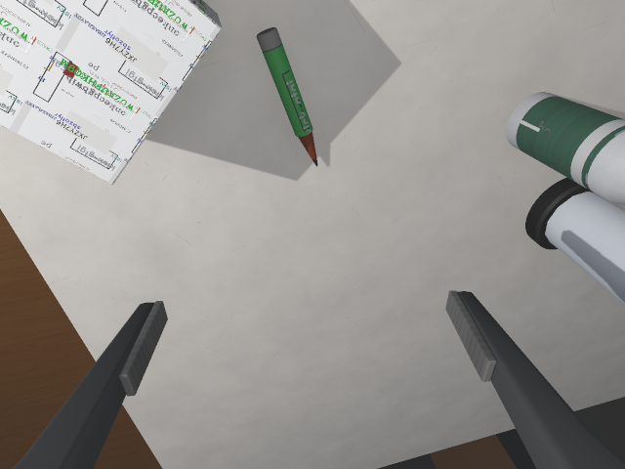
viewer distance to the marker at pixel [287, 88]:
0.279 meters
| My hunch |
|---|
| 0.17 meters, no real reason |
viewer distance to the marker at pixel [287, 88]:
0.279 meters
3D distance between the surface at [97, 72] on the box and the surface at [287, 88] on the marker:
0.13 meters
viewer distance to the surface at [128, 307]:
0.376 meters
